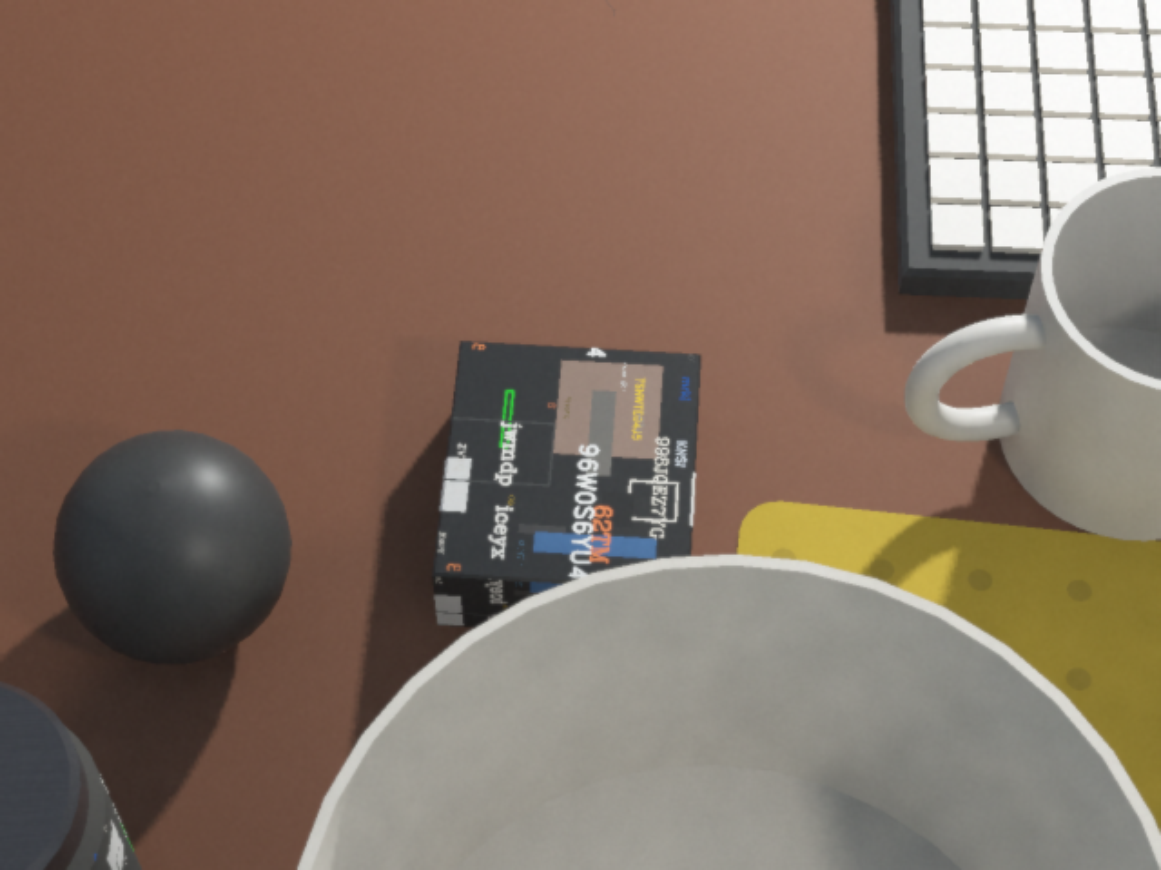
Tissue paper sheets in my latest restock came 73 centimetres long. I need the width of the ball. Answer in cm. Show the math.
Distance from the camera ≈ 63.5 cm
Endpoints: (89, 464), (255, 630)
Size in pixels = √((255 − 89)² + (630 − 464)²) = 235 px
Focal length ≈ 2280 px
Physical size = distance from the camera × size in pixels ÷ focal length = 63.5 × 235 ÷ 2280 = 6.5 cm
